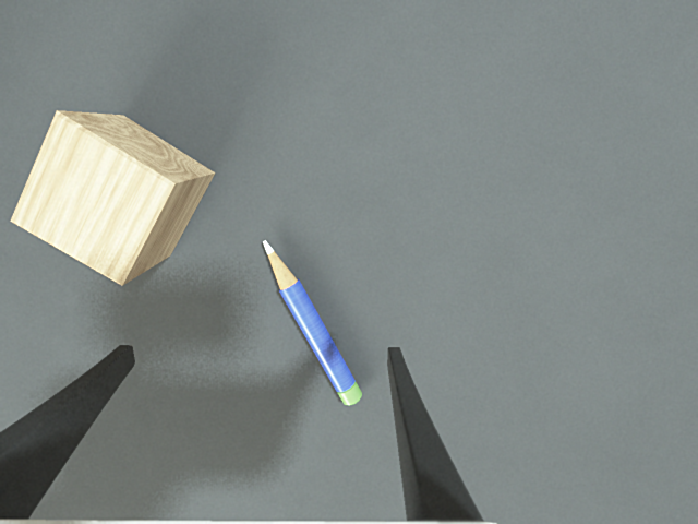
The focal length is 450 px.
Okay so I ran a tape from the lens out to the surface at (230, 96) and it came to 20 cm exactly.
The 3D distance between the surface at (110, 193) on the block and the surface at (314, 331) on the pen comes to 11 cm.
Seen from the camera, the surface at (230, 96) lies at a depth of 20 cm.
